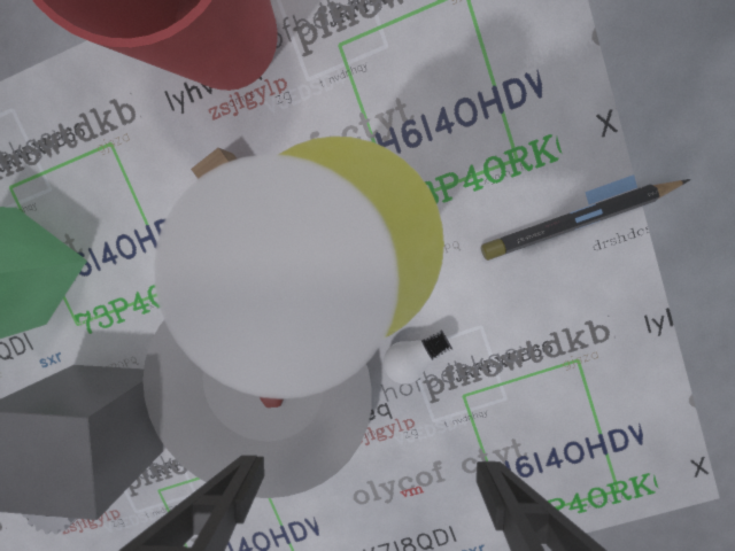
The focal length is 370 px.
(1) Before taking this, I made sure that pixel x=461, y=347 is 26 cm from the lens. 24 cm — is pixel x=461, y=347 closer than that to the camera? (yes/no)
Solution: No.
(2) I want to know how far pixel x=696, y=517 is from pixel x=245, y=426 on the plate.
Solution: 34 cm.
